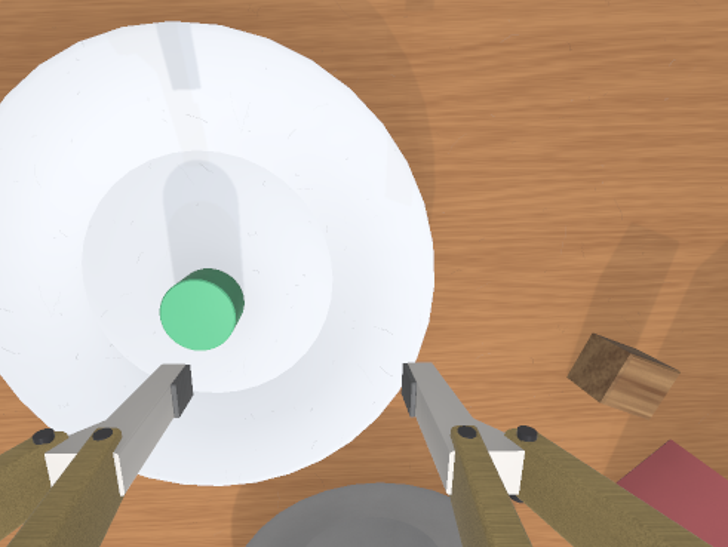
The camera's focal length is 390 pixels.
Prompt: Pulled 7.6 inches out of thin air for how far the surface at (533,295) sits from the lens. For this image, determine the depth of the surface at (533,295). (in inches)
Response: 8.5

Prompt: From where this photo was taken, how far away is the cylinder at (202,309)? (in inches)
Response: 6.5

